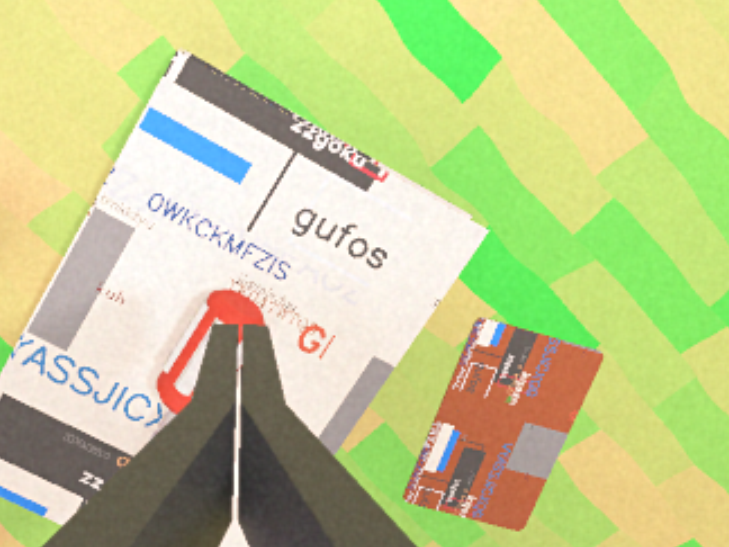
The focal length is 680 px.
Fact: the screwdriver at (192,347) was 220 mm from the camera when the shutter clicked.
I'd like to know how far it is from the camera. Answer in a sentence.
The range from the camera to the screwdriver at (192,347) is 220 mm.
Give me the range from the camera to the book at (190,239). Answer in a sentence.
The camera sees the book at (190,239) at a depth of 226 mm.
